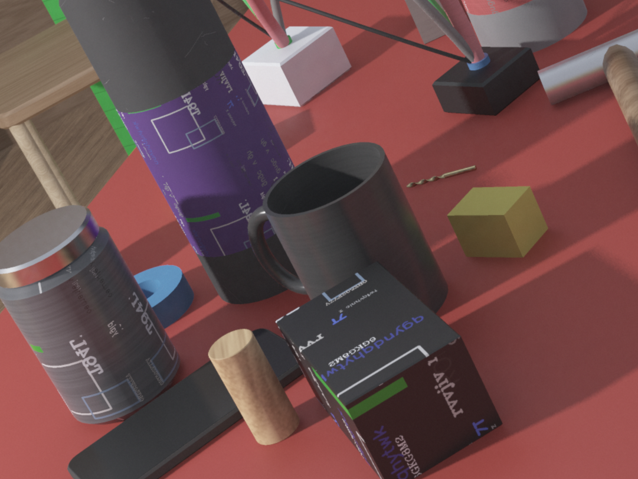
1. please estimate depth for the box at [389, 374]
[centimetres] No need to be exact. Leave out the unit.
79
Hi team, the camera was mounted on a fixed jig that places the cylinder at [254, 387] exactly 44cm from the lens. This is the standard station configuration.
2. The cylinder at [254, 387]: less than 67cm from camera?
yes
